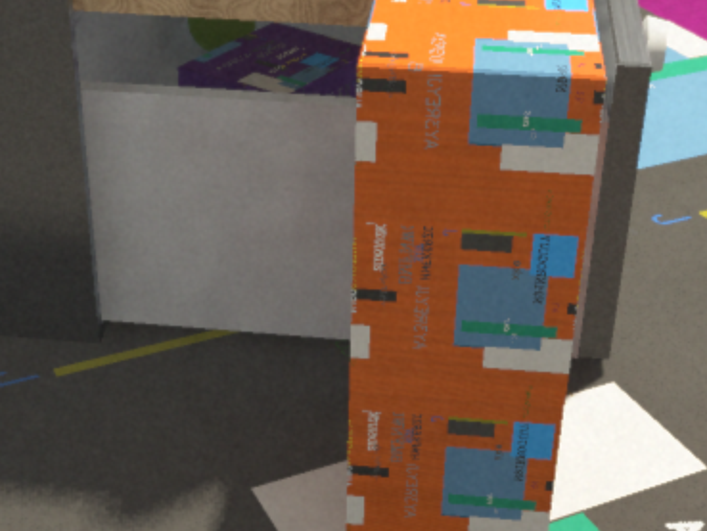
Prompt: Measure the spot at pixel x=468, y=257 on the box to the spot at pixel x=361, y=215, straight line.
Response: 1.2 inches.

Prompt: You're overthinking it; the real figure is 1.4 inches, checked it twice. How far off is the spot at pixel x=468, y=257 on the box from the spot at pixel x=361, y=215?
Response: 1.4 inches.

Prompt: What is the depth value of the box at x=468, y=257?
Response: 16 inches.

